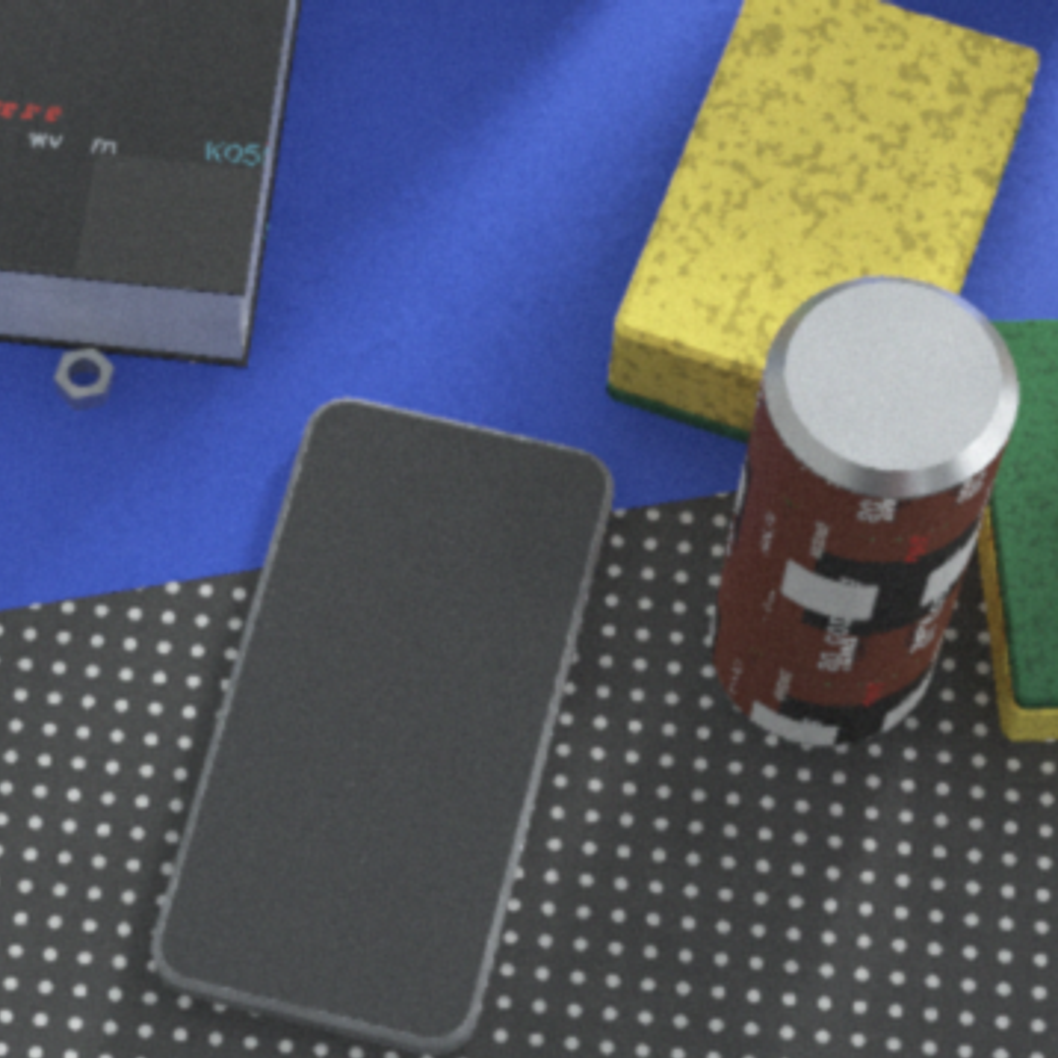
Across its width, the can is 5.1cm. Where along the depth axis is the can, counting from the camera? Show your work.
Actual size ≈ 5.1 cm (given)
Edges: (741, 482), (973, 540)
Size in pixels = √((973 - 741)² + (540 - 482)²) = 239 px
Focal length ≈ 4000 px
Depth = focal length · actual size / size in pixels = 4000 · 5.1 / 239 = 85.4 cm
